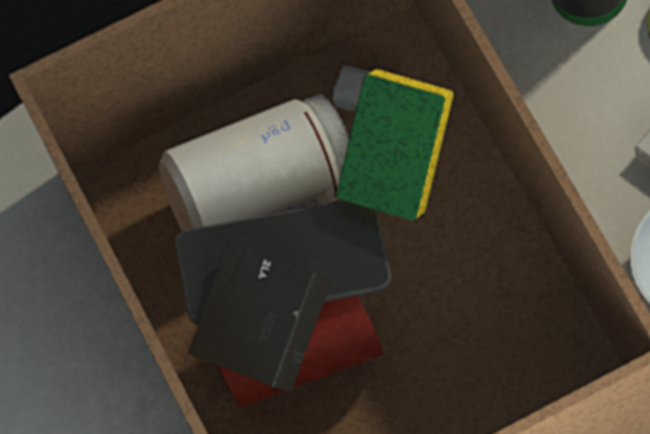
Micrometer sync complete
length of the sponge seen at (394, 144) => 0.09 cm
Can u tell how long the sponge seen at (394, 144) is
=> Roughly 0.09 m. The 0.09 cm figure must have the wrong number or unit.
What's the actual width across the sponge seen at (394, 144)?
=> That'd be about 0.06 m.
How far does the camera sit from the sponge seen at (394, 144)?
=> Roughly 2.08 m.
